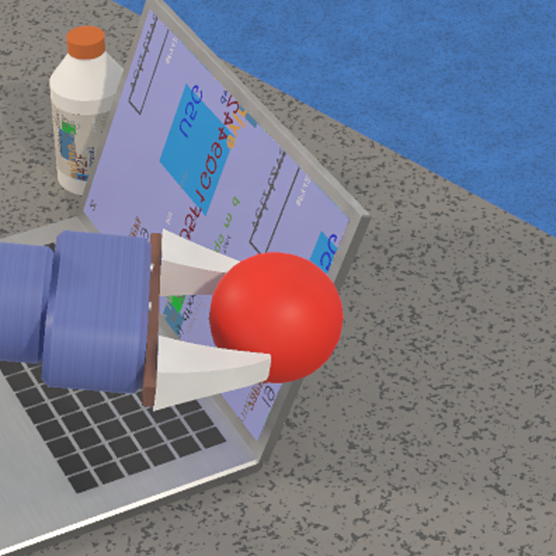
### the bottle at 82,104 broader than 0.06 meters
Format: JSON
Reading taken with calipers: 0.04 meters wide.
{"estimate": false}

